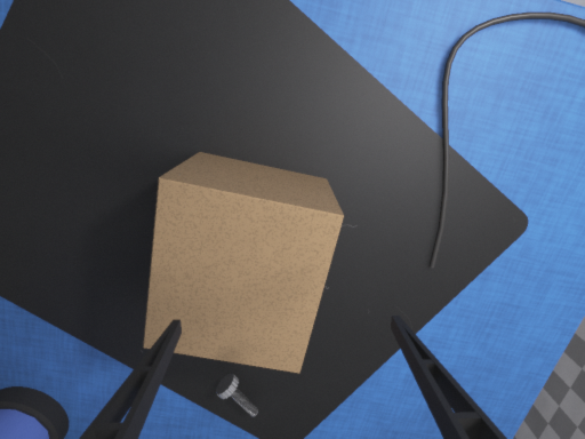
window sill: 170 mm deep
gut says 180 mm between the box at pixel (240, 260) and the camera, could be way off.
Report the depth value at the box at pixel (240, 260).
213 mm.
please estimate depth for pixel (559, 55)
269 mm.
